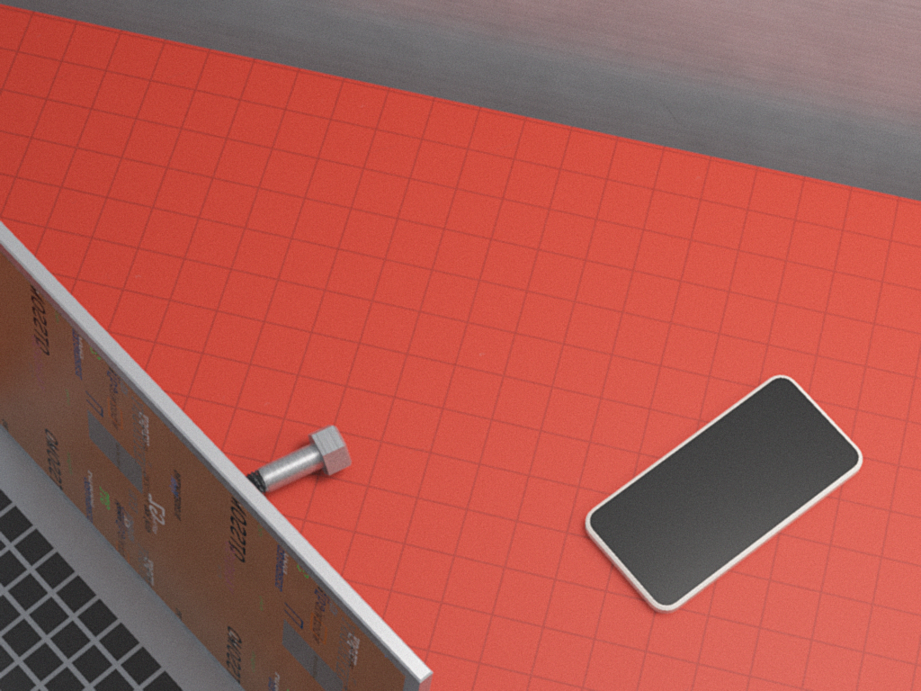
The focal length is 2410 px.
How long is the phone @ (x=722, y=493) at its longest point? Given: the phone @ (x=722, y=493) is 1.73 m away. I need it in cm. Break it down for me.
Depth = 173.0 cm (your figure)
Opposite edges: (620, 570), (825, 414)
Apparent size = sqrt((825 - 620)^2 + (570 - 414)^2) = 258 px
Real size = depth * apparent size / focal length = 173.0 * 258 / 2410 = 18.5 cm
